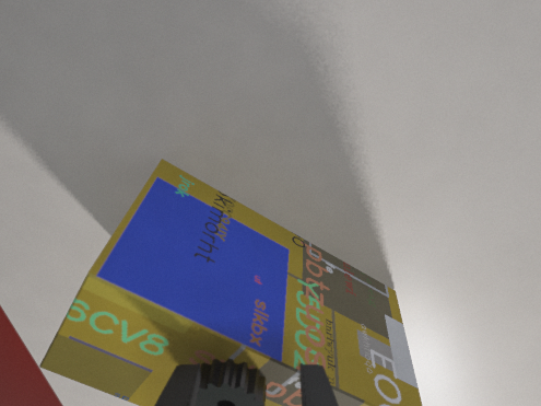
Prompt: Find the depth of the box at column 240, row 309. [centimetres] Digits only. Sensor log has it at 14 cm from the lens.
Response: 14

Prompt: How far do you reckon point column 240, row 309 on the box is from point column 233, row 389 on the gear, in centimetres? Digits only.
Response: 2.6

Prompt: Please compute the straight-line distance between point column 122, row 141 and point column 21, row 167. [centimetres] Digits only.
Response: 5.4

